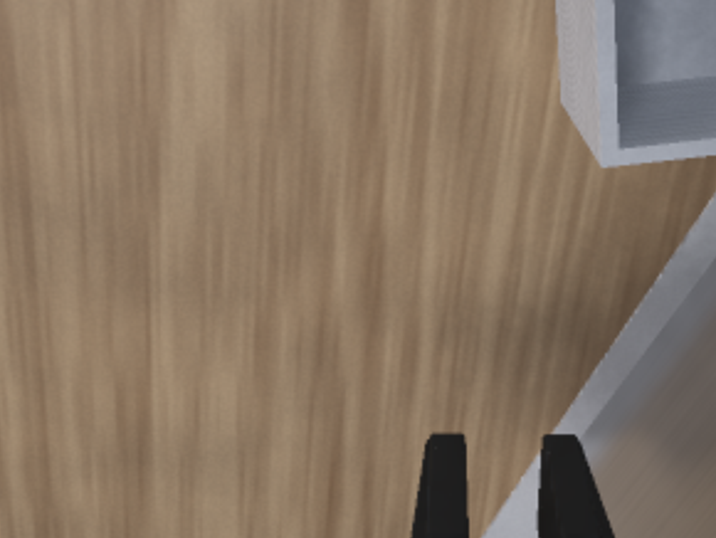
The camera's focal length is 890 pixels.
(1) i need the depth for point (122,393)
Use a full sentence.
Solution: In camera coordinates, point (122,393) has a depth of 8.4 inches.
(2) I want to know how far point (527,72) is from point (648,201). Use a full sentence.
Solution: Measured in 3D, the distance from point (527,72) to point (648,201) is 1.6 inches.
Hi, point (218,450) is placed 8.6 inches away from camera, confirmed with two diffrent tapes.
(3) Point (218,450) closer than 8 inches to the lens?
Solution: no
